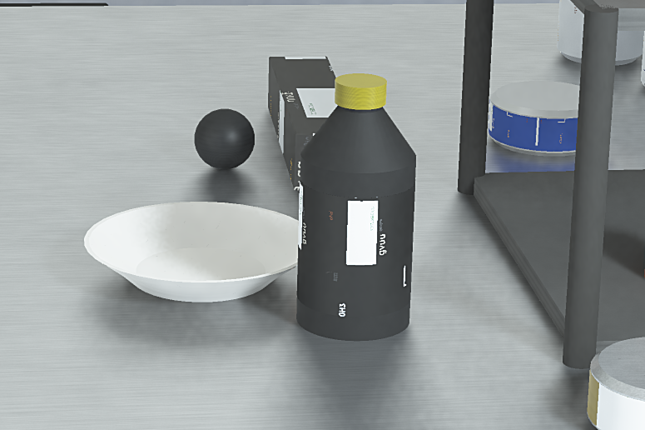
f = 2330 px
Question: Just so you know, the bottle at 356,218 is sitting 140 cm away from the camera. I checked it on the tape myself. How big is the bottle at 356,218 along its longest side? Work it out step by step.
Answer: Distance = 140.0 cm (from the question)
Opposite edges: (352, 340), (361, 73)
Size in the image = √((361 - 352)² + (340 - 73)²) = 267 px
Real size = distance × size in the image / focal length = 140.0 × 267 / 2330 = 16.0 cm
